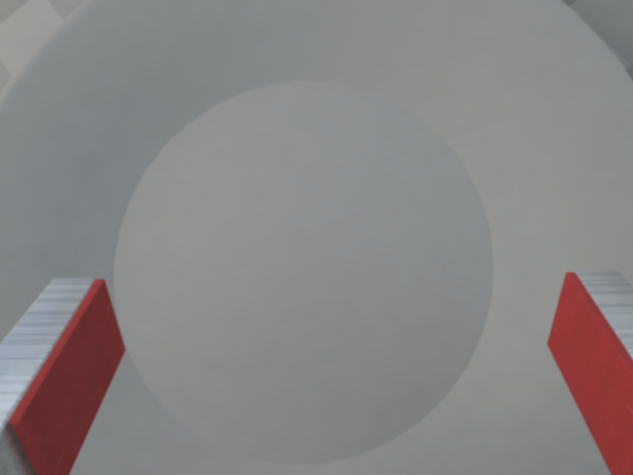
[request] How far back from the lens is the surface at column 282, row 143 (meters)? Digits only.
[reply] 0.166
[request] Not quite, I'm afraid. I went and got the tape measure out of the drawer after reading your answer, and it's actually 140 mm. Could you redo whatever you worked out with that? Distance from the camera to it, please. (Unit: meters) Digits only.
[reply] 0.14
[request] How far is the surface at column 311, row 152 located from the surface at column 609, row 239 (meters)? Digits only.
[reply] 0.073
